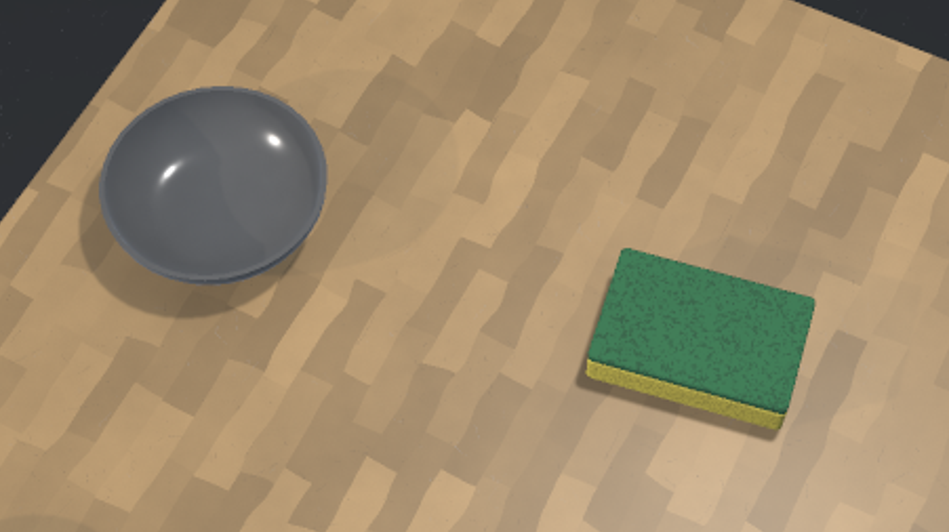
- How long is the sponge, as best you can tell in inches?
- 4.3in.
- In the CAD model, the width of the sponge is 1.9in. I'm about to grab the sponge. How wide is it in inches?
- 1.9in.
